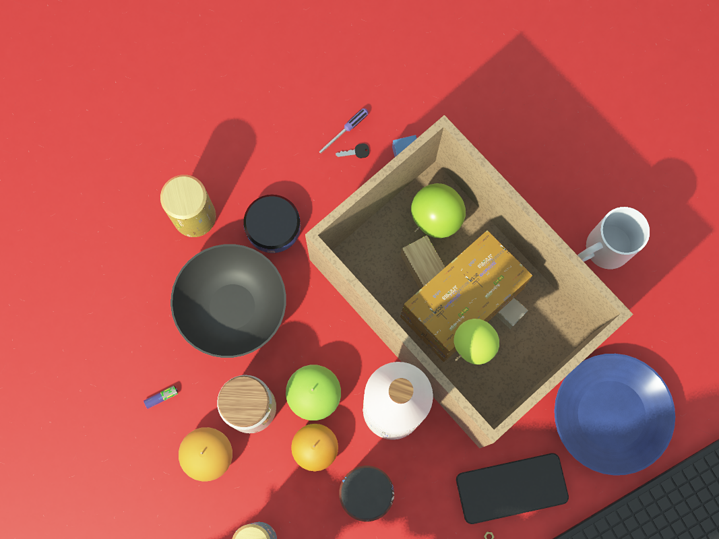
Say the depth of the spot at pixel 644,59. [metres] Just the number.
1.78

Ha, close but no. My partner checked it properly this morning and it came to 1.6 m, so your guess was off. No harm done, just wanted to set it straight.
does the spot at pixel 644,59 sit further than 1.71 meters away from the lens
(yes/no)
No.

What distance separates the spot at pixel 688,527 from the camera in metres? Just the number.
1.46

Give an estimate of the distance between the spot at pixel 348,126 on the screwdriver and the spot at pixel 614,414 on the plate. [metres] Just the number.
0.53

